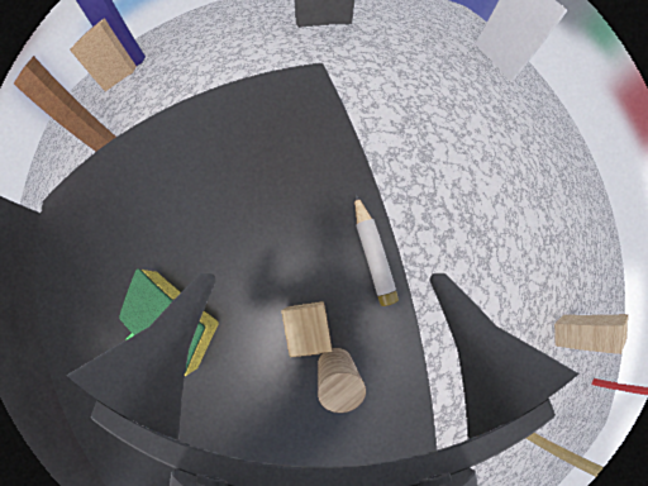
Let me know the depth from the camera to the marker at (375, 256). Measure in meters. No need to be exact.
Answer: 0.17
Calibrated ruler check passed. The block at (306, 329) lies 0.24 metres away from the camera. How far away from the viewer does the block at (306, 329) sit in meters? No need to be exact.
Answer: 0.24
